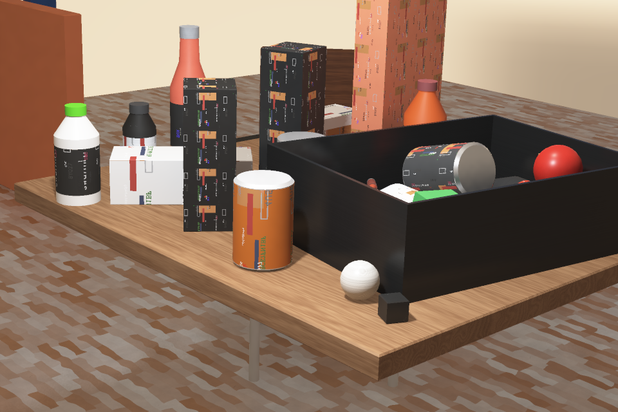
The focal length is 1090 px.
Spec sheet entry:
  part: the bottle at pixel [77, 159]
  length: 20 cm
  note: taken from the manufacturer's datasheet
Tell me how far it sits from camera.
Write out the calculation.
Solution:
Real size ≈ 20.0 cm, as given
Edges: (75, 103), (78, 205)
Size in pixels = √((78 - 75)² + (205 - 103)²) = 102 px
Depth = focal length · real size / size in pixels = 1090 · 20.0 / 102 = 213.7 cm
